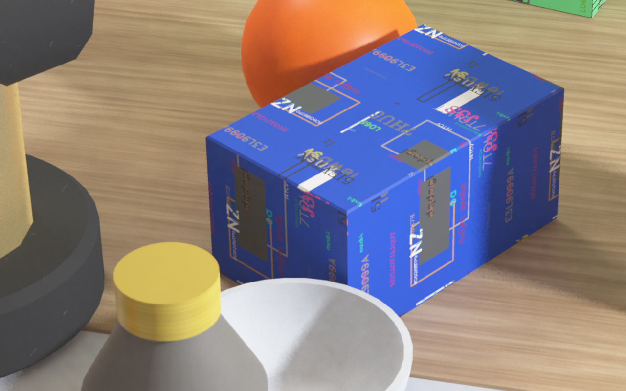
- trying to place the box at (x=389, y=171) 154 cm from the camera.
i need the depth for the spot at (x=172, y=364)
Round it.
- Estimated at 59 cm.
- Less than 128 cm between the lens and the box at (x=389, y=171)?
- Yes
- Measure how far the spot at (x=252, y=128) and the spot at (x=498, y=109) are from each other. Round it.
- About 9 cm apart.
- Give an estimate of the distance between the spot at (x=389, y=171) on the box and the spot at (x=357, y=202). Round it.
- Straight line: 2 cm.
